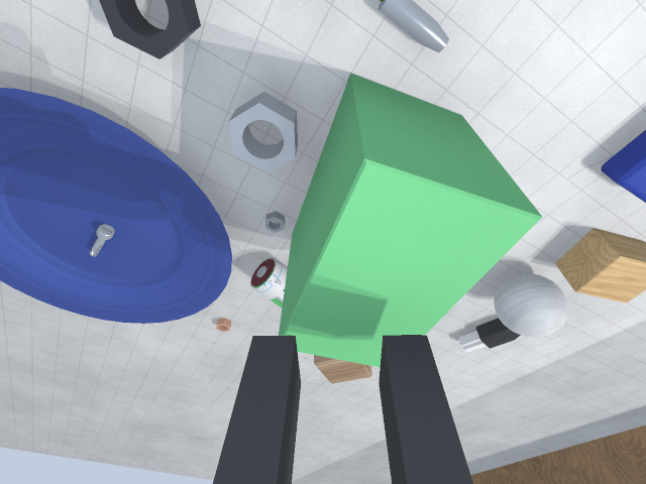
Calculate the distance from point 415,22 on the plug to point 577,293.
20 cm

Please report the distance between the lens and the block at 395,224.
9 cm

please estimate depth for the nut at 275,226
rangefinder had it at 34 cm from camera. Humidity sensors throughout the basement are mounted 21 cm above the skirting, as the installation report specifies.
34 cm

